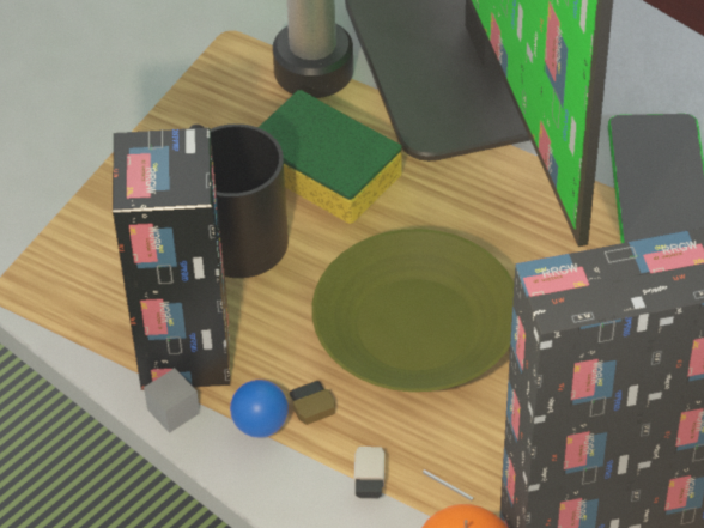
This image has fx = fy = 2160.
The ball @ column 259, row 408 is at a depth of 1.57 m.
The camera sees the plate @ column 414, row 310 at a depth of 1.67 m.
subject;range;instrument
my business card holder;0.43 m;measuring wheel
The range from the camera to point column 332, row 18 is 1.78 m.
